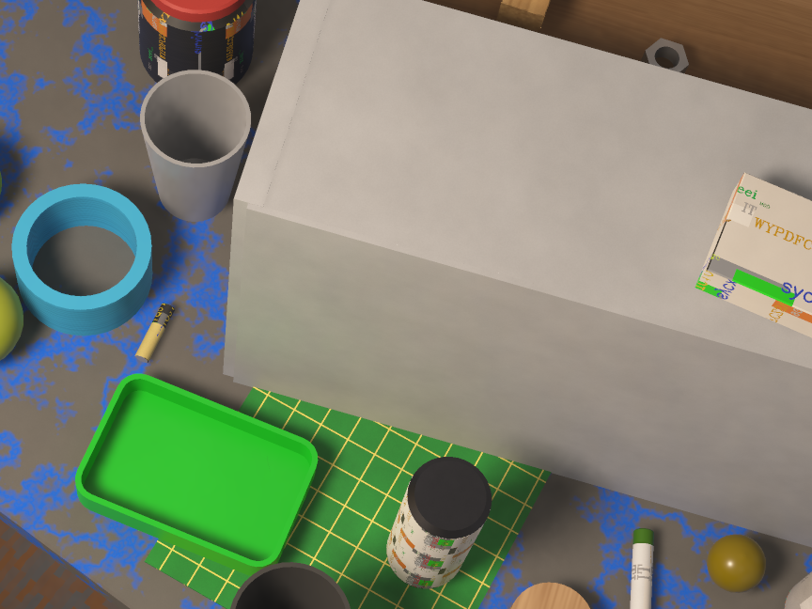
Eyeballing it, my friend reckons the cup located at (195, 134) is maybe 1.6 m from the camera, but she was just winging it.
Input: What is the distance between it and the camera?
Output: 1.345 m
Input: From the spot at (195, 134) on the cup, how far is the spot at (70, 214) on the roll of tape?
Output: 0.107 m
